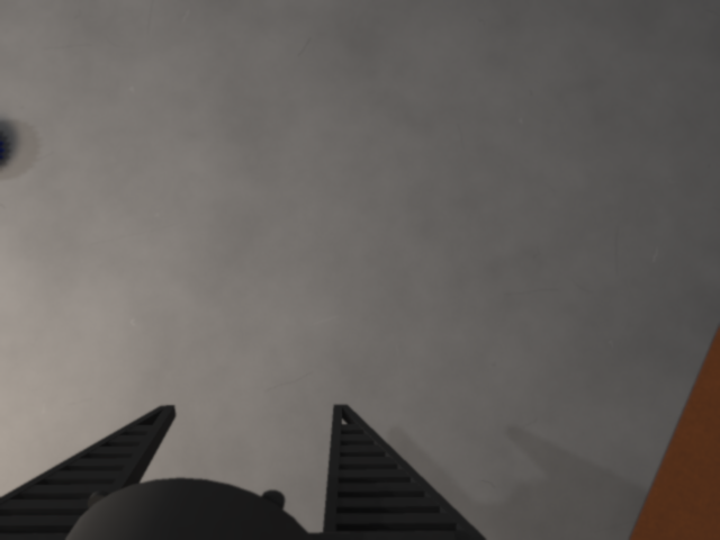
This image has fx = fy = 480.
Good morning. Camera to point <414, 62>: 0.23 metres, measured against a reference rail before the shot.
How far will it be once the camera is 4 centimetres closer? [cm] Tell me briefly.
It works out to 19 centimetres.
